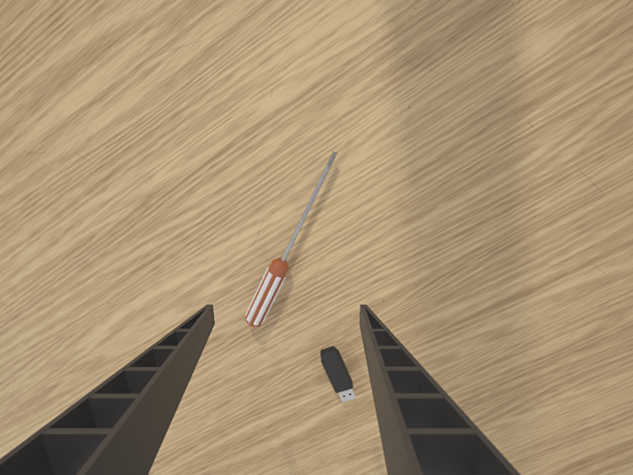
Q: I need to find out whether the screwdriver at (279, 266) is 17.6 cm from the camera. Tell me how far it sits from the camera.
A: 23.9 cm
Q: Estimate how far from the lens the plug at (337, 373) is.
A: 27.3 cm
